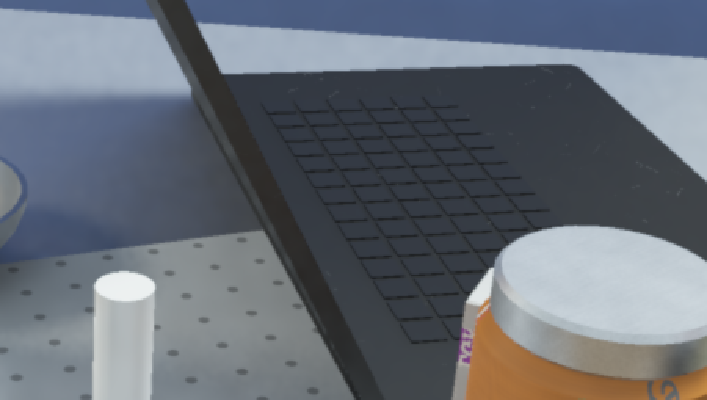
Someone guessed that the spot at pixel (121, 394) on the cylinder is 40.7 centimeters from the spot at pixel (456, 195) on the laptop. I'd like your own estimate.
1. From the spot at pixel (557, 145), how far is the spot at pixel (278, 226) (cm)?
33.7 centimetres
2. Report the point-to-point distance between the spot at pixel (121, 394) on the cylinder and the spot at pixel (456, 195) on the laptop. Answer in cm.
30.4 centimetres
